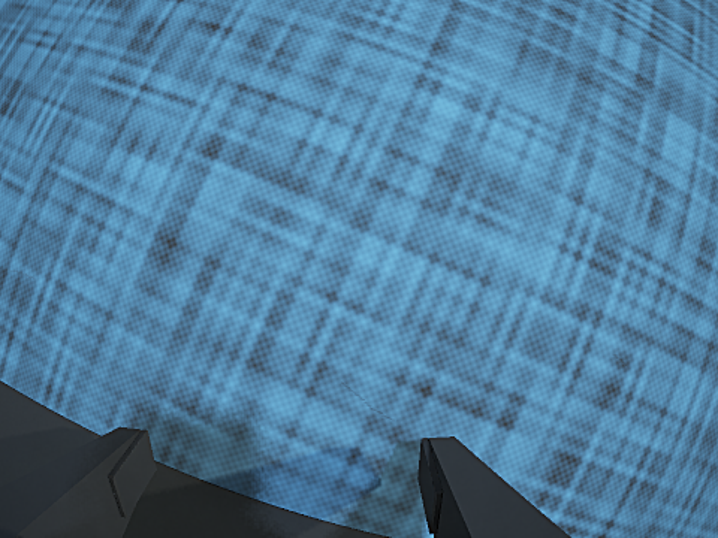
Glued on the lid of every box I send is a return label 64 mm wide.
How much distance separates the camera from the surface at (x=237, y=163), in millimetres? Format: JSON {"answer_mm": 121}
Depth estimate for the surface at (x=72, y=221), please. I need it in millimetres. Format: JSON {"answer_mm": 121}
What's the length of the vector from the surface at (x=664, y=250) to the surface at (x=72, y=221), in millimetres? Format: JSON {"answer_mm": 181}
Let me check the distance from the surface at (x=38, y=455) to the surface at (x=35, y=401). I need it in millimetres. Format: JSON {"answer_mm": 18}
